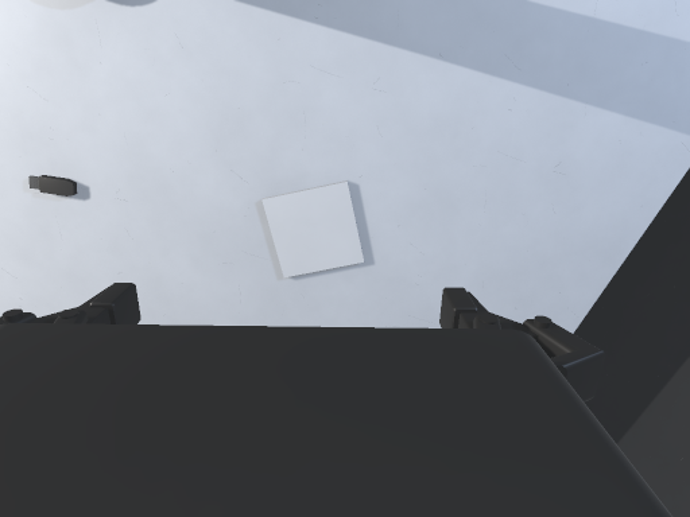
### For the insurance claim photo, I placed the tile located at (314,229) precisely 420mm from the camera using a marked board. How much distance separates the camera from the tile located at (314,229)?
420mm

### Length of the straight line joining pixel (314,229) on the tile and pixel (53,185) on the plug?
~237mm

